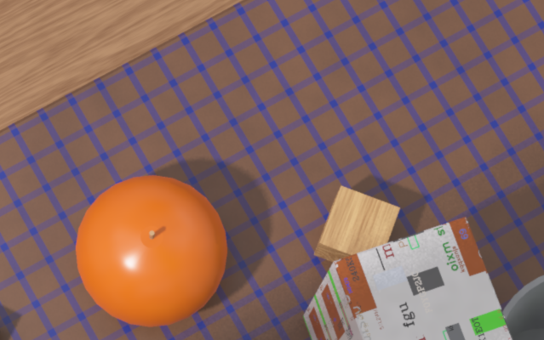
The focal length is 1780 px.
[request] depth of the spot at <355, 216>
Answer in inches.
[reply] 37.2 inches
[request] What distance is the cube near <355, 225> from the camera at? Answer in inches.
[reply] 37.2 inches
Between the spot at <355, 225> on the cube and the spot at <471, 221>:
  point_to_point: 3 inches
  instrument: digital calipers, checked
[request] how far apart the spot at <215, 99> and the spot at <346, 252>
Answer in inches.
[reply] 4.7 inches
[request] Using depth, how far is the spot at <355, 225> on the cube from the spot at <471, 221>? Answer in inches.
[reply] 3 inches
